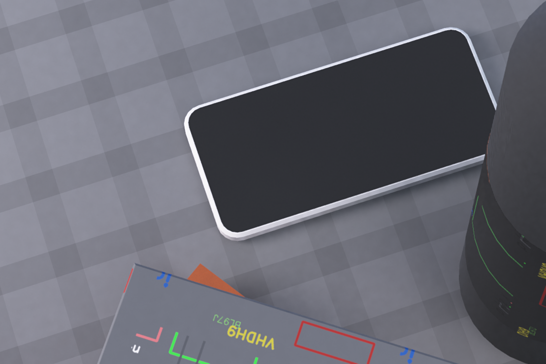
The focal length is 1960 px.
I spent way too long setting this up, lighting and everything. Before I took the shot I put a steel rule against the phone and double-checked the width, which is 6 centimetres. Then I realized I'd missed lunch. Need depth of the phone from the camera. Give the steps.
Physical size = 6.0 cm (from the question)
Opposite edges: (324, 66), (367, 200)
Apparent size = √((367 - 324)² + (200 - 66)²) = 141 px
Depth = focal length × physical size / apparent size = 1960 × 6.0 / 141 = 83.4 cm
